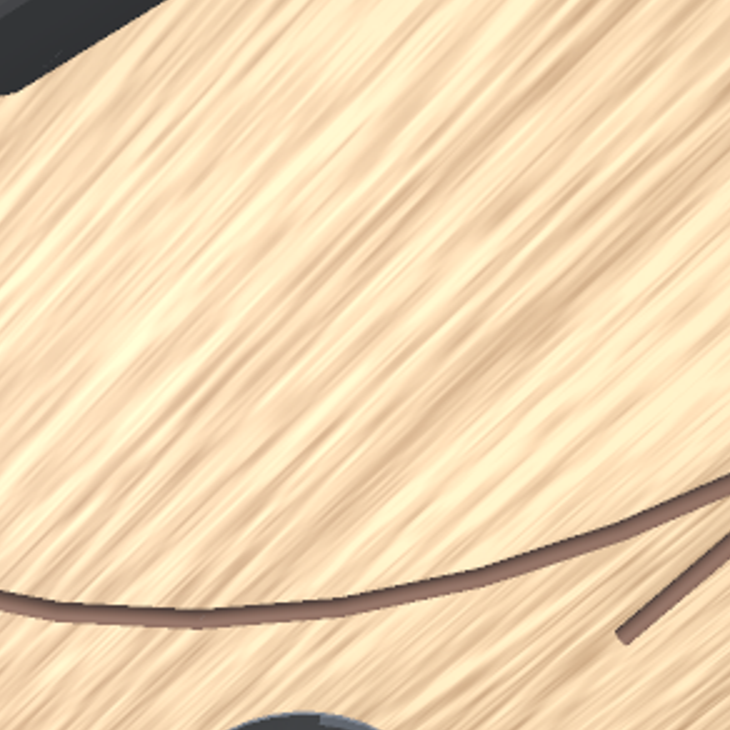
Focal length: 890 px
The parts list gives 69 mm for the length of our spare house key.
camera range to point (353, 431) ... 159 mm.
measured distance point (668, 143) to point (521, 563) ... 80 mm.
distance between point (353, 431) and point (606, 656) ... 70 mm.
